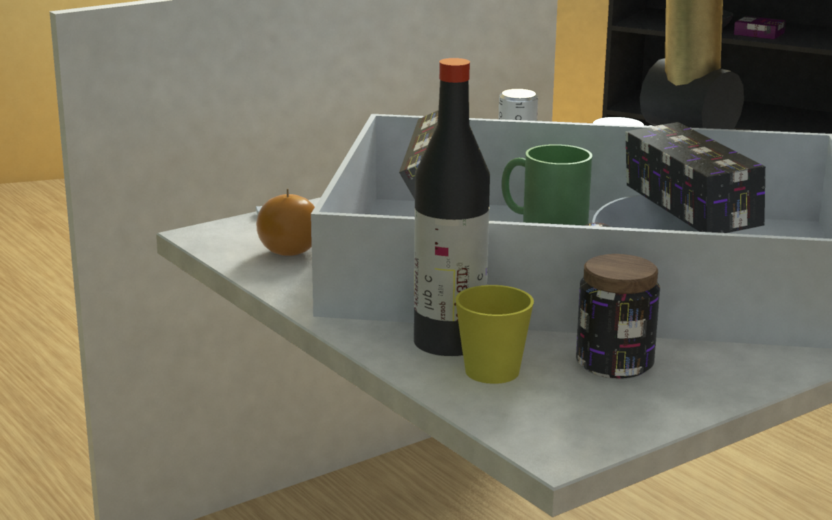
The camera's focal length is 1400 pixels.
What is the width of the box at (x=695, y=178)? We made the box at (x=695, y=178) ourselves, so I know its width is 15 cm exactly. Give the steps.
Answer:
True size = 15.0 cm, as given
There's nothing to calculate: the width is 15.0 cm.
